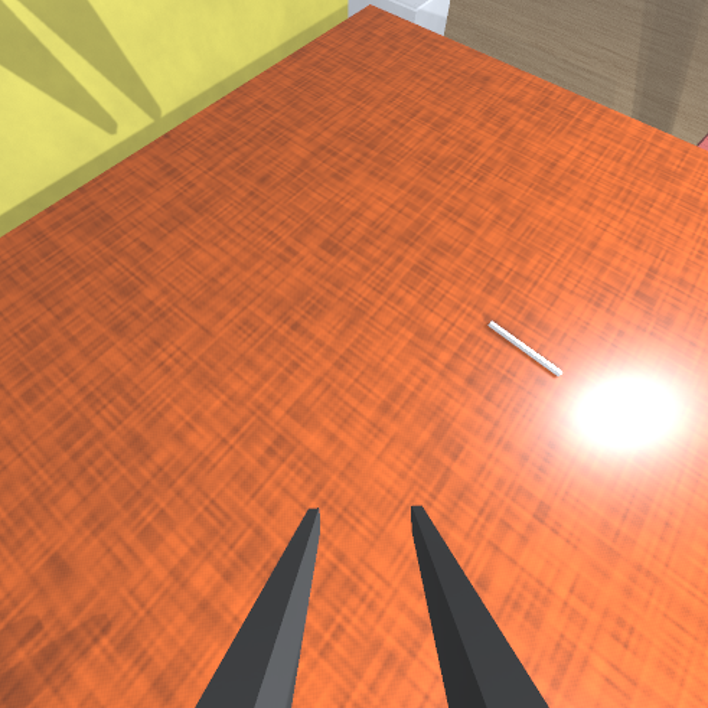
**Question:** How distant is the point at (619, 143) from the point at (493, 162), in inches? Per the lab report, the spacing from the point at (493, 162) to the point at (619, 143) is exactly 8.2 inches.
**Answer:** I get 8.2 inches.

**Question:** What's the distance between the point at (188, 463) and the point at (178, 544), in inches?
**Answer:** I get 2.7 inches.

